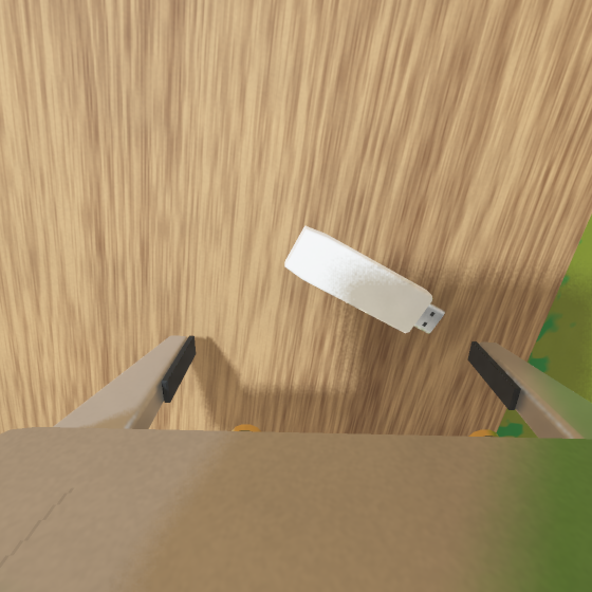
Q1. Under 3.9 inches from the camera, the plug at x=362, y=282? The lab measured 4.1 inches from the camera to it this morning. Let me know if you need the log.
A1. no

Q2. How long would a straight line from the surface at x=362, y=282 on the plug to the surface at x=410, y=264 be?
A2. about 0.7 inches

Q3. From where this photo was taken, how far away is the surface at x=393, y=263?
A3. about 4.3 inches

